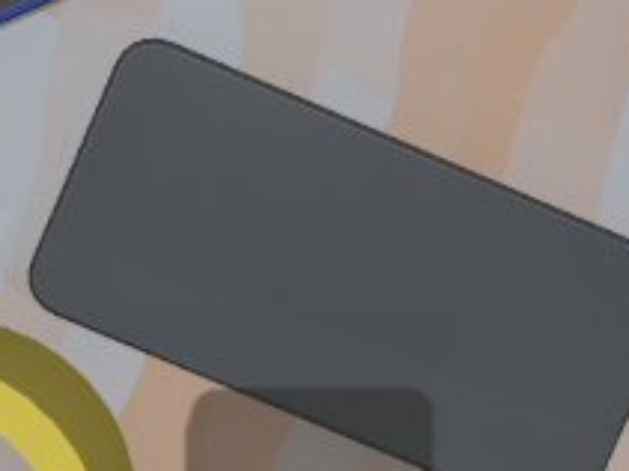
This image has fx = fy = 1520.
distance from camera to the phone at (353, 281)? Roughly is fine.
38 cm
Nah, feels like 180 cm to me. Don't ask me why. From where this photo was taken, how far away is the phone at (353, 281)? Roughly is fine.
38 cm
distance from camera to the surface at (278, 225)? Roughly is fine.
38 cm
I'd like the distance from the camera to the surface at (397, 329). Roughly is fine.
38 cm
